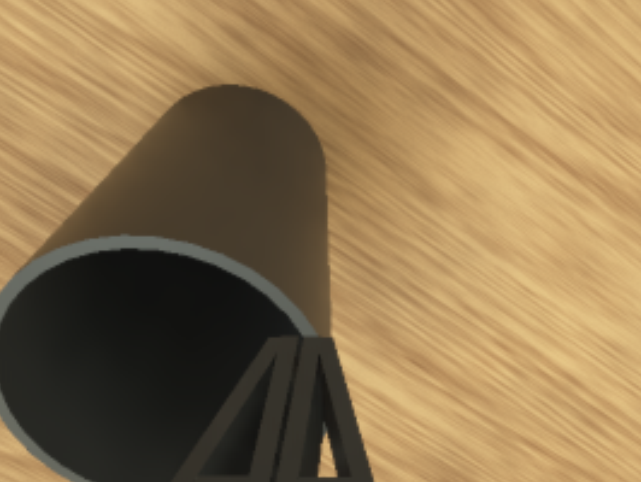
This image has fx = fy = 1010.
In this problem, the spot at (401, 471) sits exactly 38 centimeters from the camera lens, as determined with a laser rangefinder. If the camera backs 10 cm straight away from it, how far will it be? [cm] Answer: 48 cm
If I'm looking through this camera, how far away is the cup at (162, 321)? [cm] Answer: 29.3 cm
